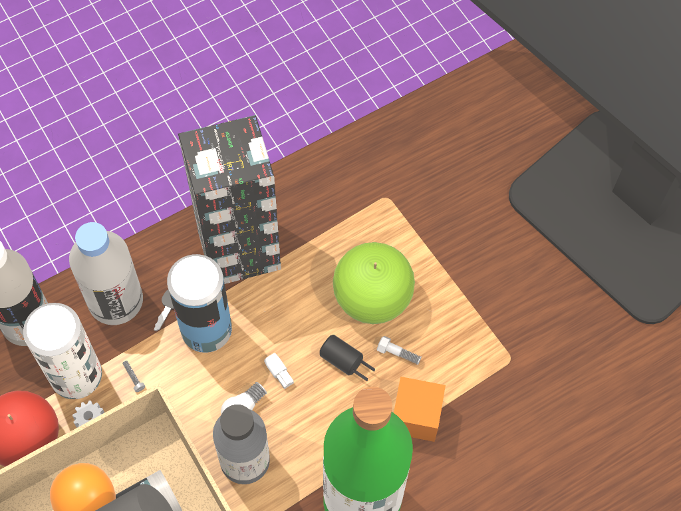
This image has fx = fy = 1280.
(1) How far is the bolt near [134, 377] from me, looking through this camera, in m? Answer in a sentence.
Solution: The range from the camera to the bolt near [134, 377] is 1.296 m.
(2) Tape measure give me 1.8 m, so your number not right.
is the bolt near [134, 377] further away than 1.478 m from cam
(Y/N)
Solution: Y
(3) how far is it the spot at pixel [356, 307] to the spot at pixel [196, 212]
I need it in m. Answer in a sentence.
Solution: Measured in 3D, the distance from the spot at pixel [356, 307] to the spot at pixel [196, 212] is 0.259 m.
